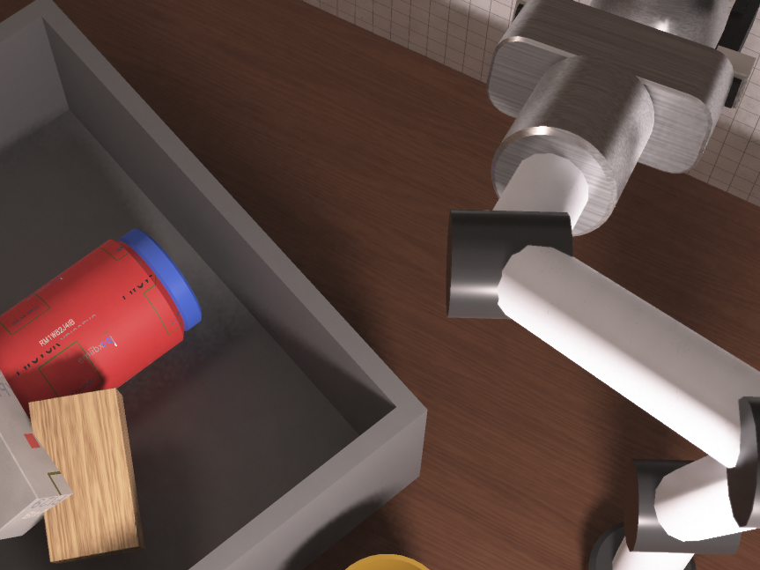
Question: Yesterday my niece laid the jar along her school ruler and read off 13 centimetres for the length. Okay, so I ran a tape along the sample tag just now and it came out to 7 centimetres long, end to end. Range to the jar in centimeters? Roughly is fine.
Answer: 99 centimetres

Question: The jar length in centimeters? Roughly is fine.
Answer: 13 centimetres

